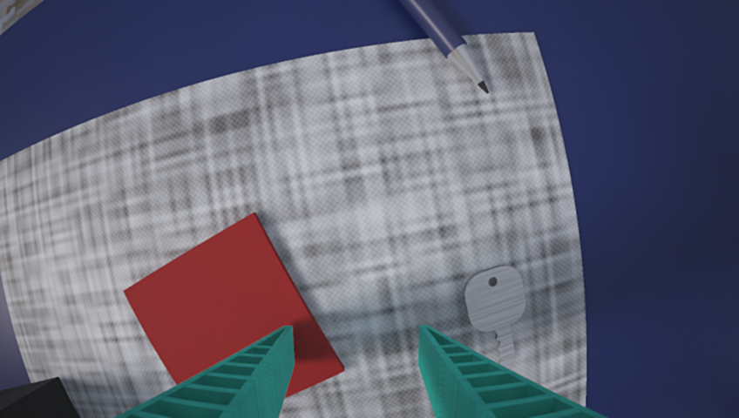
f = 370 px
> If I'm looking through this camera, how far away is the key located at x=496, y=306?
142 mm
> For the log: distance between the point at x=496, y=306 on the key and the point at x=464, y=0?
135 mm
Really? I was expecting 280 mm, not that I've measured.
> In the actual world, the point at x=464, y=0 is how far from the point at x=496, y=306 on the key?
135 mm
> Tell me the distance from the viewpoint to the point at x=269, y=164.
141 mm
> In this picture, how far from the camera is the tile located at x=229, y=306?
137 mm
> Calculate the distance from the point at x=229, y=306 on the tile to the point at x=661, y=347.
223 mm
